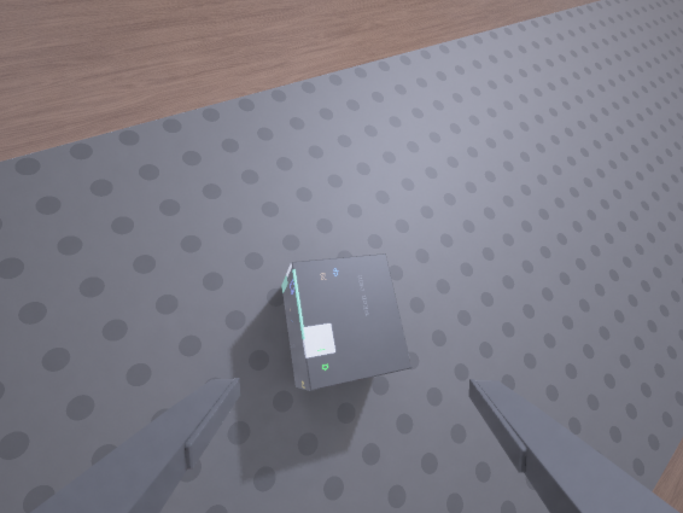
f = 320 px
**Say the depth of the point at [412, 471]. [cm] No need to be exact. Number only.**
26

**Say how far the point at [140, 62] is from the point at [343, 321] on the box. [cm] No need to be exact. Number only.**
133

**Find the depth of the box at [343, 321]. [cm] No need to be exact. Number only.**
22

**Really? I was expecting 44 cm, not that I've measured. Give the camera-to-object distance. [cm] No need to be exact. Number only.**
22

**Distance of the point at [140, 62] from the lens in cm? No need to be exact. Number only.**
112

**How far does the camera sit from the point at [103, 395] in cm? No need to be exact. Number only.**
23

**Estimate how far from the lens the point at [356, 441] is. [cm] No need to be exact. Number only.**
26

